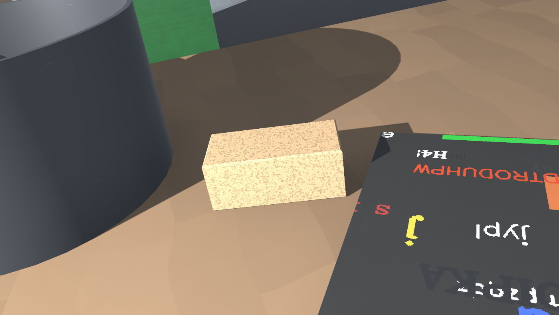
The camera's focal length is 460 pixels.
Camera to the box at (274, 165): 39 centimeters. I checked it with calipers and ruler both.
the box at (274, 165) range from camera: 39 centimeters
